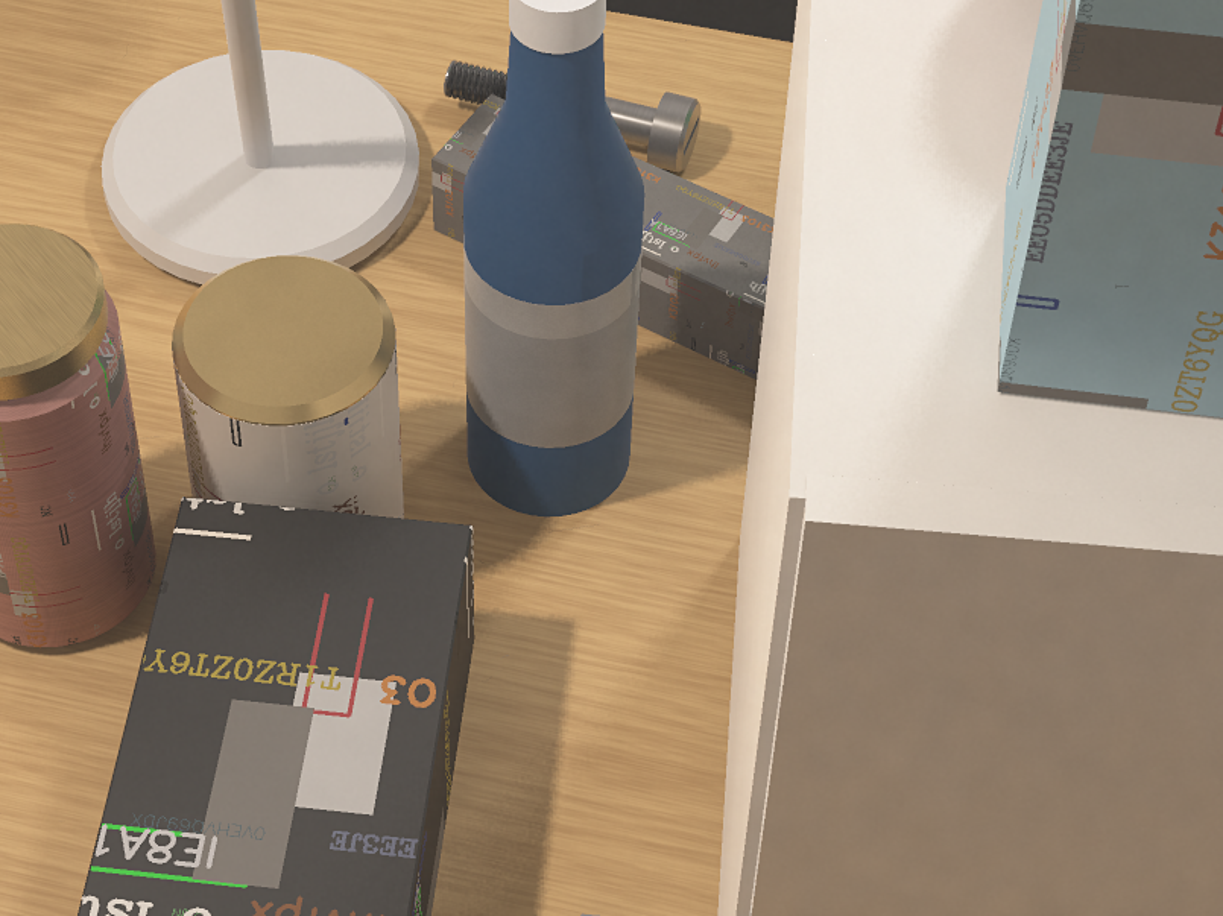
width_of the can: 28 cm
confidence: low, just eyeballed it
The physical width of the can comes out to 7.1 cm.
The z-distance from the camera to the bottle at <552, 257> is 88.5 cm.
